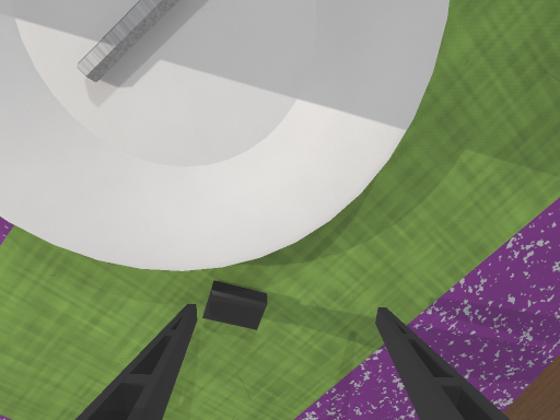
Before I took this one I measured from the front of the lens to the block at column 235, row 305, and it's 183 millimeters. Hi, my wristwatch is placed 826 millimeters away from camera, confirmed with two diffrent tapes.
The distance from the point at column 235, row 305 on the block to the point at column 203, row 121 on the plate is 121 millimeters.
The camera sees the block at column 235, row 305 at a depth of 183 millimeters.
